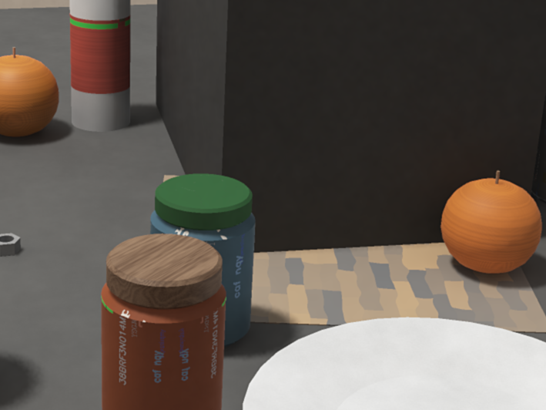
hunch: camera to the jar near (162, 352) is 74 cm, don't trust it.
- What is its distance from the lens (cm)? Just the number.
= 53.6
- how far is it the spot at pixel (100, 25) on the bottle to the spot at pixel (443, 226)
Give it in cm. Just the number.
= 42
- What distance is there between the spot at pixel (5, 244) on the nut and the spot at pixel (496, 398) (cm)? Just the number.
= 38.8
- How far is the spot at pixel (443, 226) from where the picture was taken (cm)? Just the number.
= 86.7
